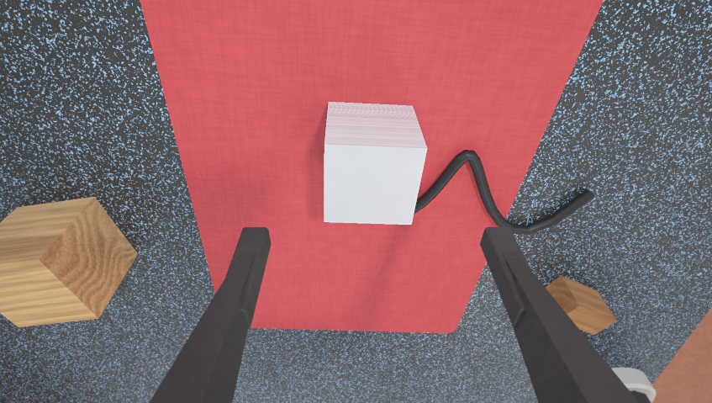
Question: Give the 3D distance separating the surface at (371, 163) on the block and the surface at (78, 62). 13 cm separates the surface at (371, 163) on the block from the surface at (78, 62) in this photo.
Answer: The distance from the surface at (371, 163) on the block to the surface at (78, 62) is 13 cm.

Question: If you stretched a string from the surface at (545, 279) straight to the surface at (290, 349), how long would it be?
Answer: From the surface at (545, 279) to the surface at (290, 349) it is 20 cm.

